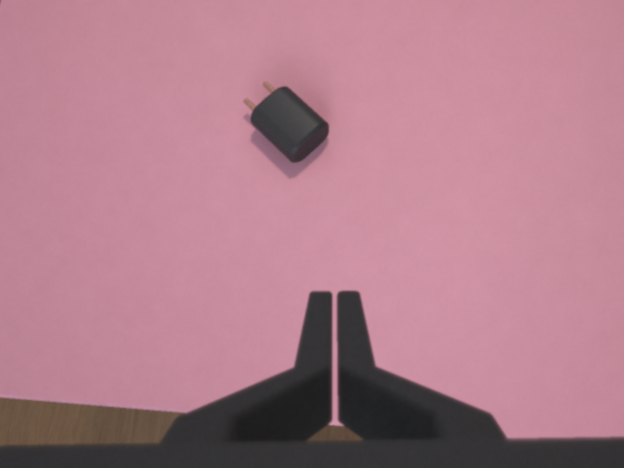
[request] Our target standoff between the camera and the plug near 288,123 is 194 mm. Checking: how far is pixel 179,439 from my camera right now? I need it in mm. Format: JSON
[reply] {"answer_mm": 91}
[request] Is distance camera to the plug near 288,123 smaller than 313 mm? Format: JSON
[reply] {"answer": false}
